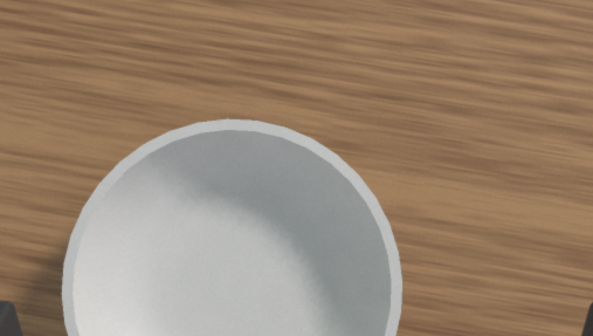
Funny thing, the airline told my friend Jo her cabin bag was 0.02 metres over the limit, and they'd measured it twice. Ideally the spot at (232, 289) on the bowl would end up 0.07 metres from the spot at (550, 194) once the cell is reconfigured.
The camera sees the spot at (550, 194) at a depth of 0.22 metres.
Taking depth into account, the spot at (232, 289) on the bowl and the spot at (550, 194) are 0.1 metres apart.
